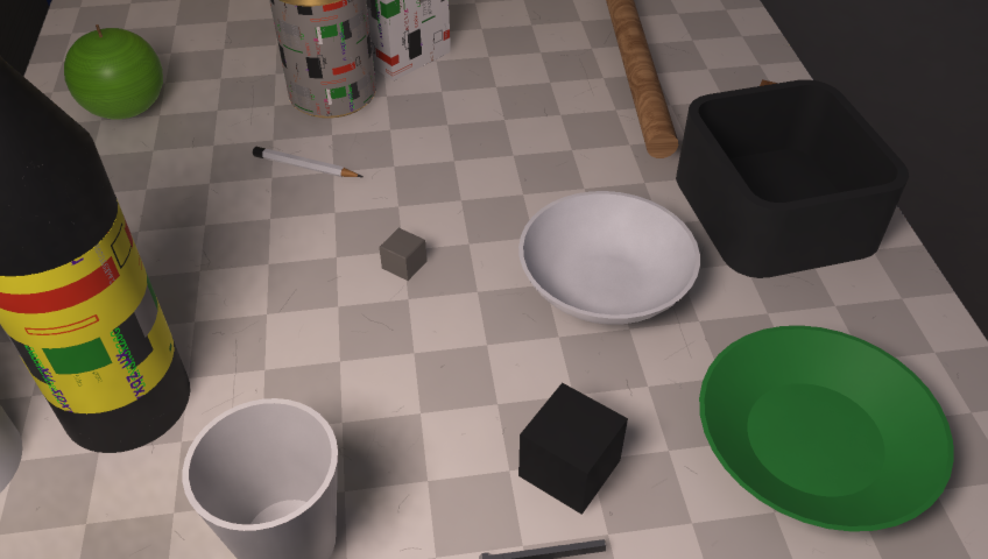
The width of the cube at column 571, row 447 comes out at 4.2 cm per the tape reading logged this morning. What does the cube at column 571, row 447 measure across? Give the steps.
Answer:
True size = 4.2 cm (from the question)
So the width is 4.2 cm.
